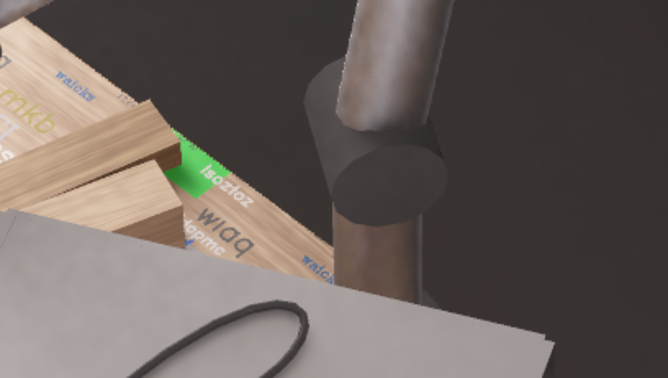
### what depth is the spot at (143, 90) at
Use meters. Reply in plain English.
The depth is 3.1 meters.

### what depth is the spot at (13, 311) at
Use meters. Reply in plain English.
Estimated at 2.3 meters.

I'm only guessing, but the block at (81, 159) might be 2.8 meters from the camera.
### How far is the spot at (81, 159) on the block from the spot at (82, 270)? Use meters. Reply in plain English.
roughly 0.5 meters

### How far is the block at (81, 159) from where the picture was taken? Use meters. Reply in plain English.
Roughly 2.7 meters from the viewpoint.

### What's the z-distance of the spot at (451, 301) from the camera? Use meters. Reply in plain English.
The depth is 3 meters.

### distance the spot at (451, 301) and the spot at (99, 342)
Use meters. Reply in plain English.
Around 0.7 meters, point to point.

